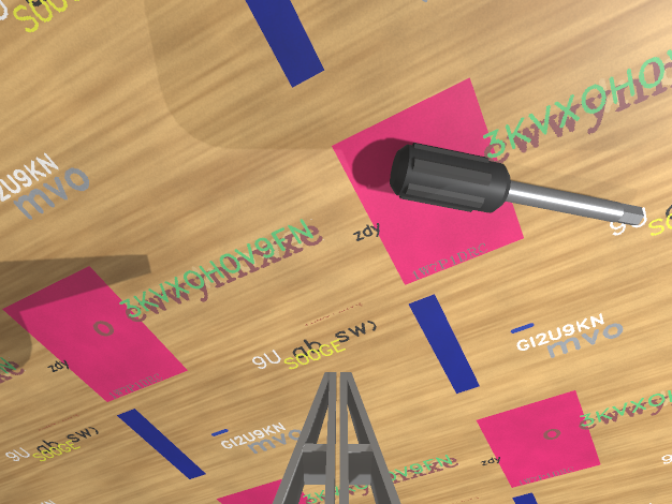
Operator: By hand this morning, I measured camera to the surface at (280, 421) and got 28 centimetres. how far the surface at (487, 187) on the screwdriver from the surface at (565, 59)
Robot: 5.6 centimetres.
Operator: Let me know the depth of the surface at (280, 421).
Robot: 28 centimetres.
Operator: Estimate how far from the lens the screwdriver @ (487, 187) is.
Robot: 17.4 centimetres.
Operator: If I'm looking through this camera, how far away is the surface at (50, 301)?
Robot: 23.3 centimetres.
